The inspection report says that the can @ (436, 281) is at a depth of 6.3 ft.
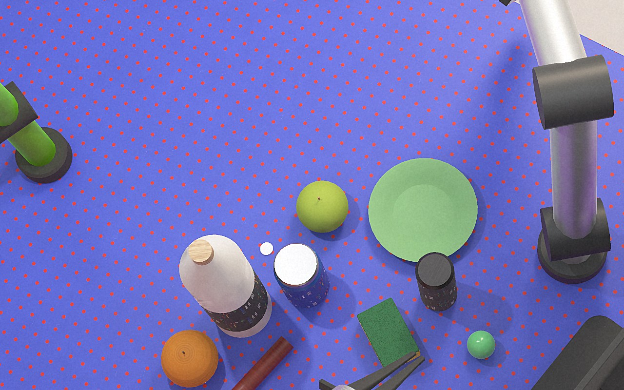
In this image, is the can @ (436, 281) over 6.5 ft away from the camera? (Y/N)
N
